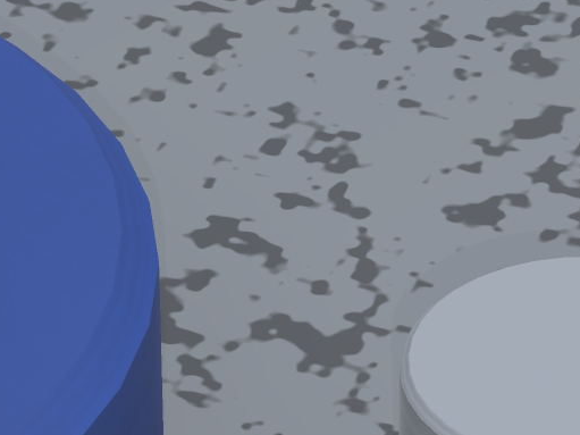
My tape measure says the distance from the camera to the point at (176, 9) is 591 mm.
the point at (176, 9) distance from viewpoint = 591 mm
